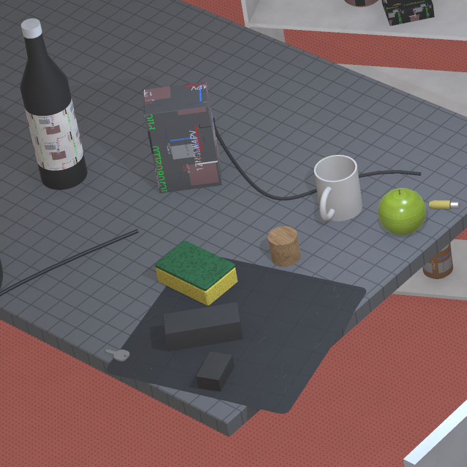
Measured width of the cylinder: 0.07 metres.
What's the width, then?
0.07 metres.
